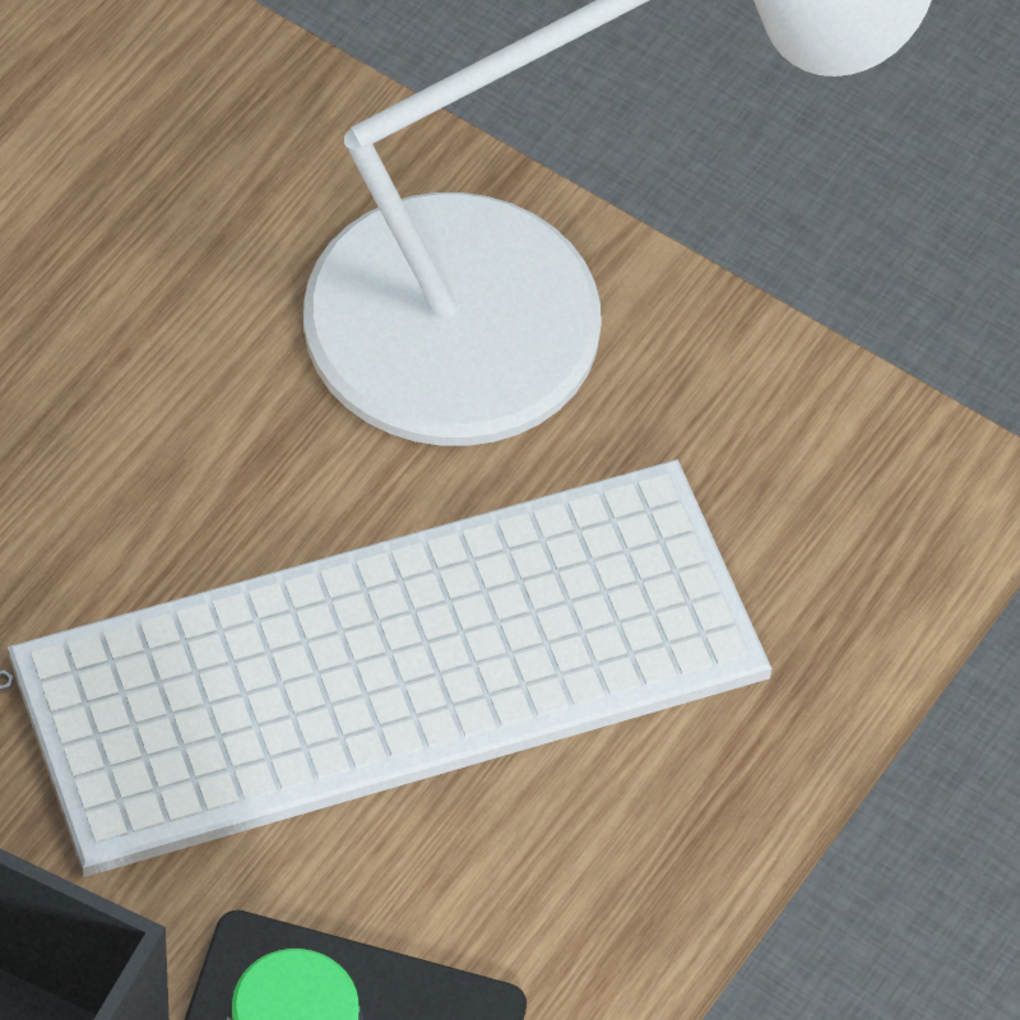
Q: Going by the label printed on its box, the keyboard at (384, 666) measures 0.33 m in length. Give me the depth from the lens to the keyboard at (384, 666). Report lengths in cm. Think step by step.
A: Actual span ≈ 33.0 cm (as stated)
Edges: (44, 762), (724, 565)
Span in the image = sqrt((724 - 44)^2 + (762 - 565)^2) = 708 px
Focal length ≈ 4230 px
Distance = focal length * actual span / span in the image = 4230 * 33.0 / 708 = 197.2 cm
